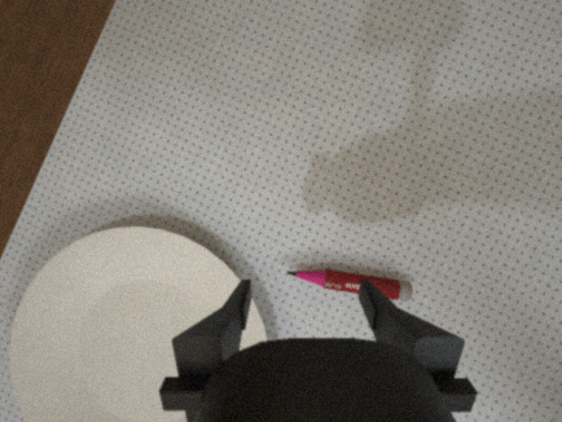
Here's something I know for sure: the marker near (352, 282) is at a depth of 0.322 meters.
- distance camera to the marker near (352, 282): 0.322 meters
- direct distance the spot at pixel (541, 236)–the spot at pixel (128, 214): 0.538 meters
